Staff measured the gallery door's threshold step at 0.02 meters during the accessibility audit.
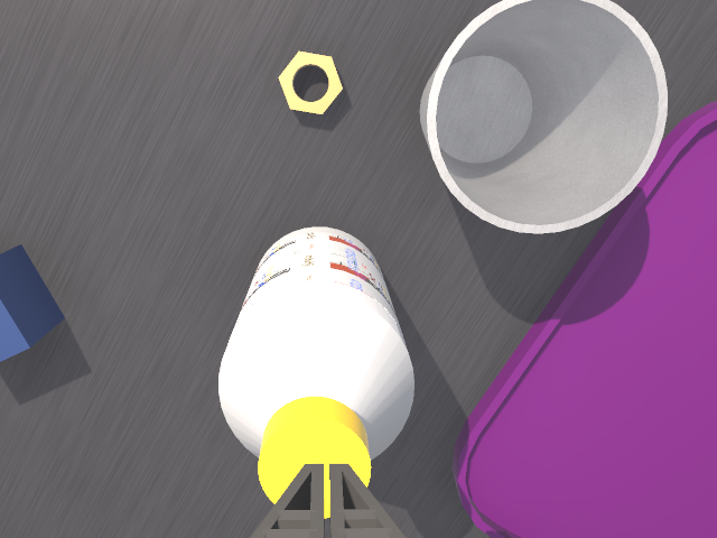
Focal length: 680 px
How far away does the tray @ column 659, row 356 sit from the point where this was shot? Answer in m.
The depth of the tray @ column 659, row 356 is 0.359 meters.
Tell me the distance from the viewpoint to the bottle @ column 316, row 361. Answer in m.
The bottle @ column 316, row 361 is at a depth of 0.202 meters.
